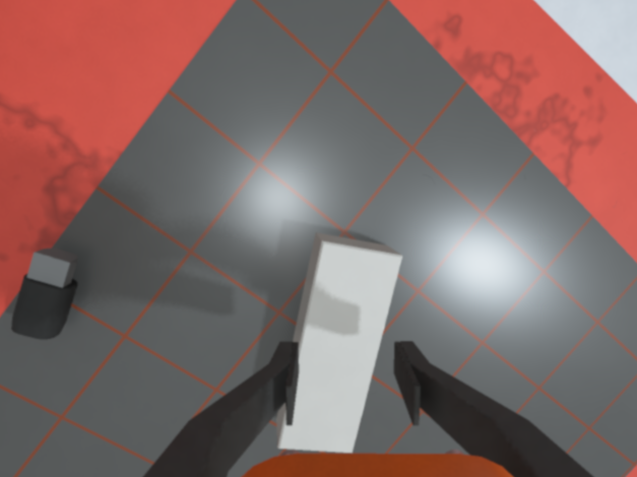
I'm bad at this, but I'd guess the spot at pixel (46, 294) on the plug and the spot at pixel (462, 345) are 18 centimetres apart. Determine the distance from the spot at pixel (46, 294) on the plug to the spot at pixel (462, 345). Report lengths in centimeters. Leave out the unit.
22.7
